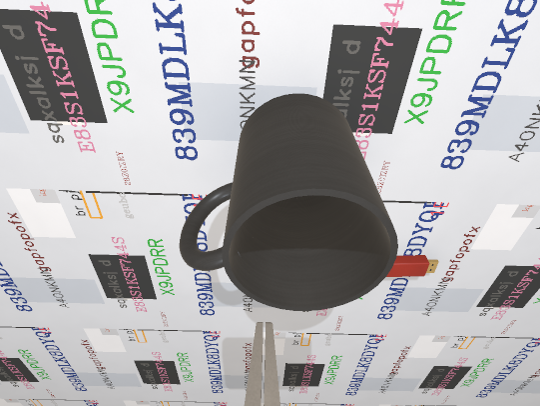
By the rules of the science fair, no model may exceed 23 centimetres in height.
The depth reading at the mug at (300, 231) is 21 centimetres.
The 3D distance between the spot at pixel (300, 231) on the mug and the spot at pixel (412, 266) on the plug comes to 13 centimetres.
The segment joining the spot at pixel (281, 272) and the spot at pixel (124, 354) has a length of 31 centimetres.
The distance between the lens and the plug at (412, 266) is 28 centimetres.
